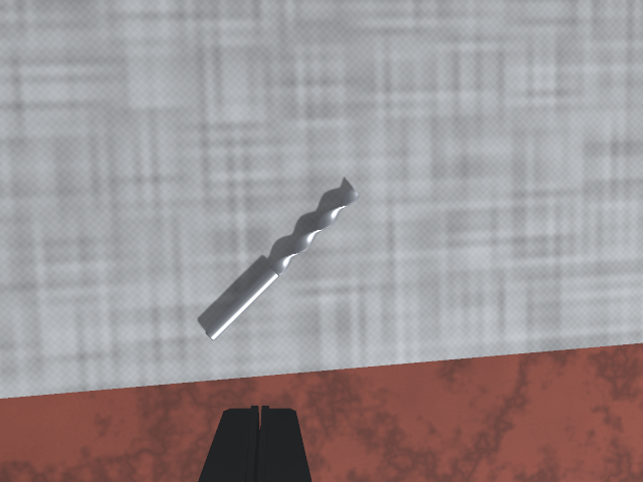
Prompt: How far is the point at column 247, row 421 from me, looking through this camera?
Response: 6 in.

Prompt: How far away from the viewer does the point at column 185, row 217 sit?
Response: 10 in.

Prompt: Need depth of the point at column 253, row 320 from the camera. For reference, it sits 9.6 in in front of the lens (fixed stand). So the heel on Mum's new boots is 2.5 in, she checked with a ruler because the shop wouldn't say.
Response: 9.6 in.

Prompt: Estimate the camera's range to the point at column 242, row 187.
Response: 9.4 in.

